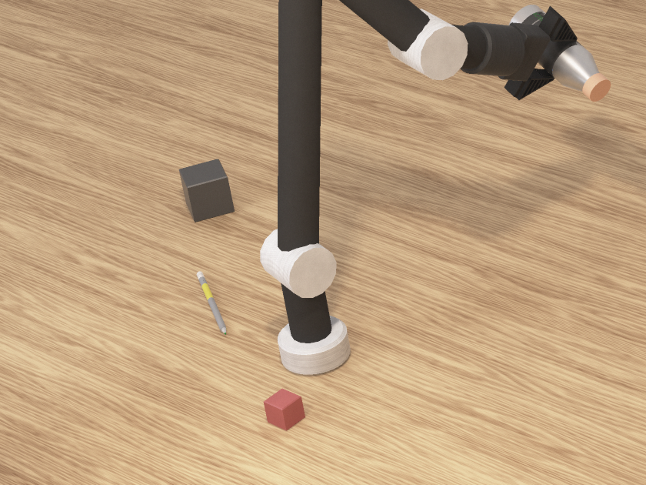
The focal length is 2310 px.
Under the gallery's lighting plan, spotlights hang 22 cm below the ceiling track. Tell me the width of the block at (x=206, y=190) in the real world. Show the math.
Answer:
Depth ≈ 292.3 cm
Edge pixels: (185, 196), (229, 184)
Apparent span = √((229 - 185)² + (196 - 184)²) = 46 px
Real span = depth × apparent span / focal length = 292.3 × 46 / 2310 = 5.8 cm
